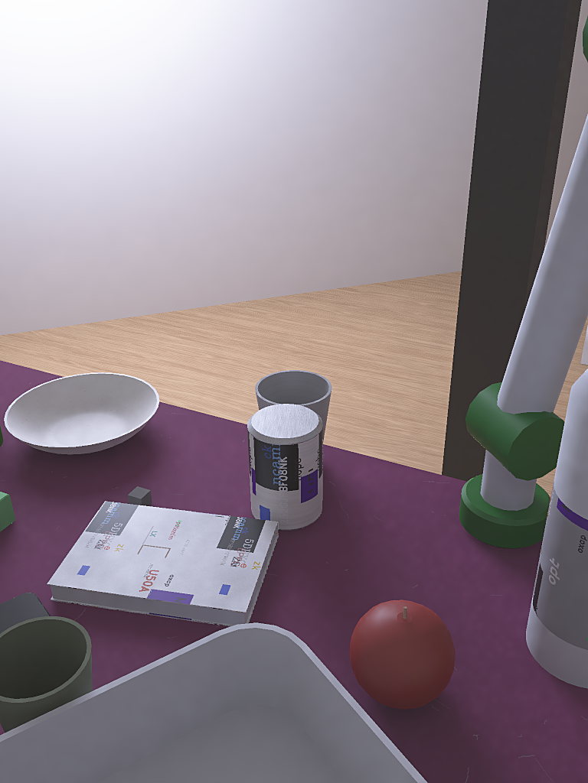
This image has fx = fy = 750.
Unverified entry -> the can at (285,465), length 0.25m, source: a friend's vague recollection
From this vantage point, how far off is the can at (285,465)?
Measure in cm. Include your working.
Actual size ~ 12.6 cm
Edges: (285, 404), (285, 530)
Apparent size = 530 - 404 = 126 px
Depth = focal length * actual size / apparent size = 750 * 12.6 / 126 = 75.0 cm
